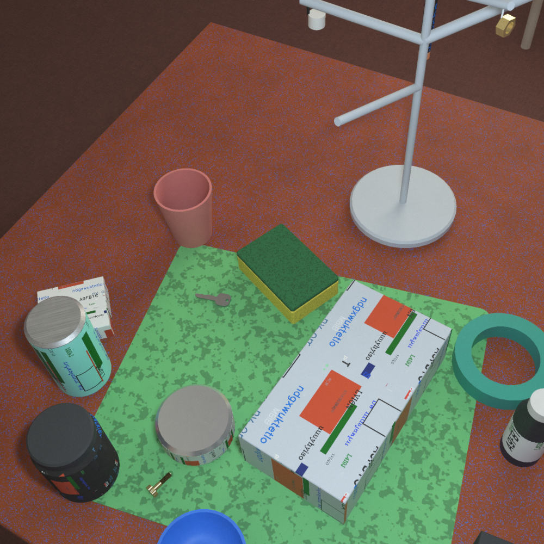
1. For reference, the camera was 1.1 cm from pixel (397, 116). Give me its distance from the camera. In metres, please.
That 1.1 cm doesn't fit this picture. I'd estimate 1.08 metres.
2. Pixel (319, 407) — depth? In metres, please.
0.732 metres
